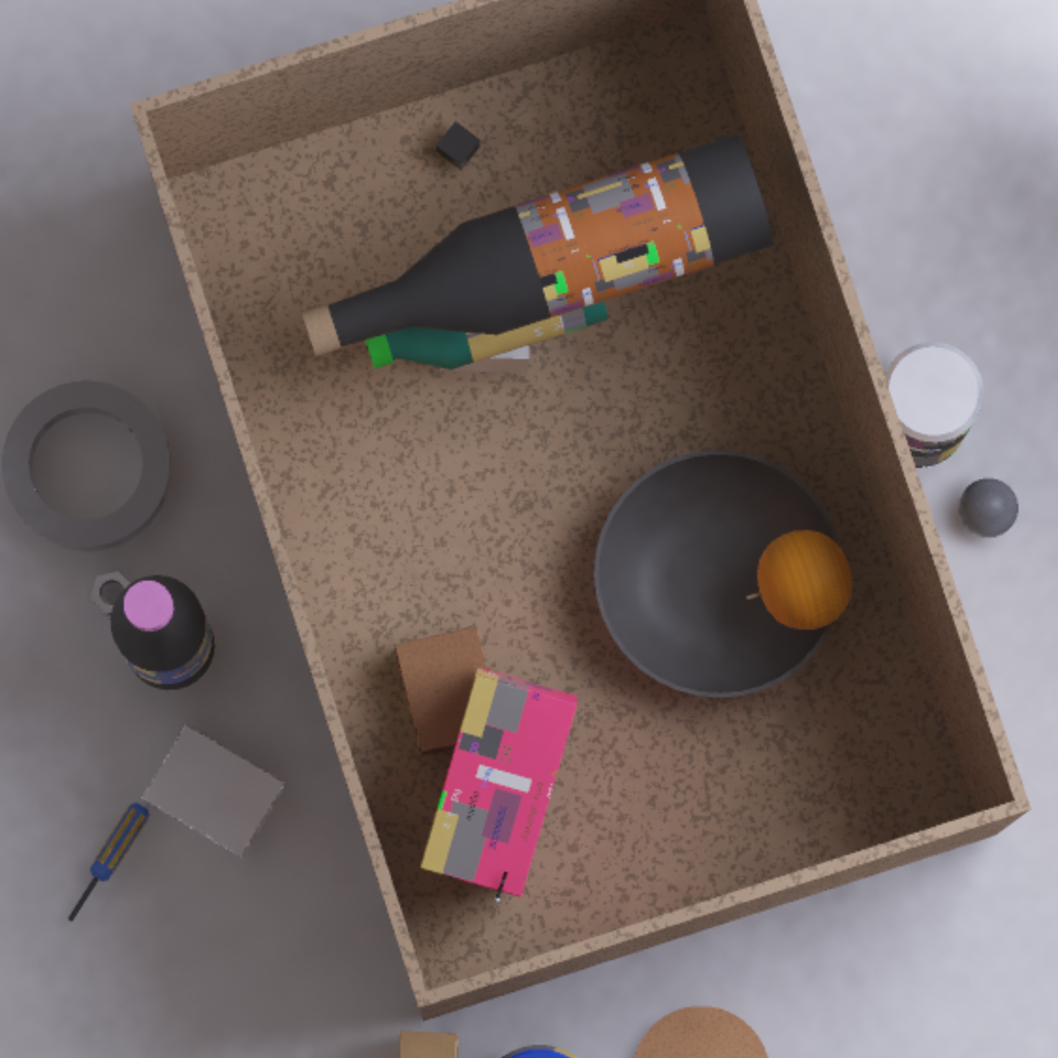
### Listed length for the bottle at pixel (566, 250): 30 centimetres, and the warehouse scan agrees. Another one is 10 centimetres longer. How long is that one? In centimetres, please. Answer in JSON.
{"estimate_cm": 40}

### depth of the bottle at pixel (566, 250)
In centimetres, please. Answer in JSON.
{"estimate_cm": 326}

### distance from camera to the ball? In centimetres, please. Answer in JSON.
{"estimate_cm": 340}

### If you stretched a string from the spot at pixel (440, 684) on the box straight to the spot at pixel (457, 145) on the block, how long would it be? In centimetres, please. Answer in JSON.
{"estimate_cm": 36}

